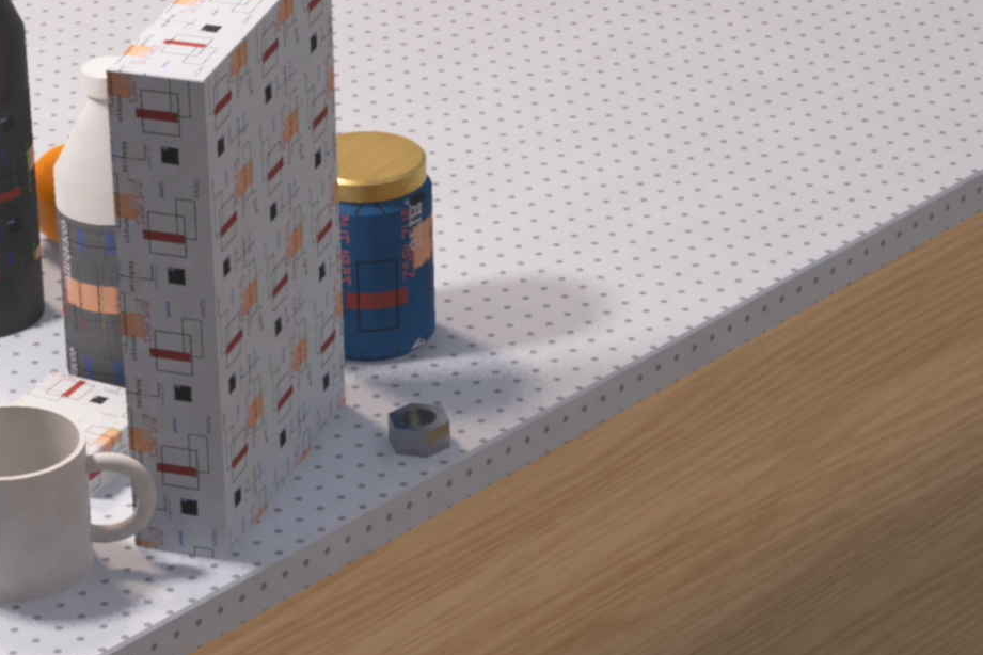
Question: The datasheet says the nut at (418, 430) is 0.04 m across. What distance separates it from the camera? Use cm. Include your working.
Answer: Real size = 4.0 cm (as stated)
Edges: (389, 429), (449, 429)
Size in the image = 449 - 389 = 60 px
Focal length: about 4390 px
Distance = focal length * real size / size in the image = 4390 * 4.0 / 60 = 292.7 cm
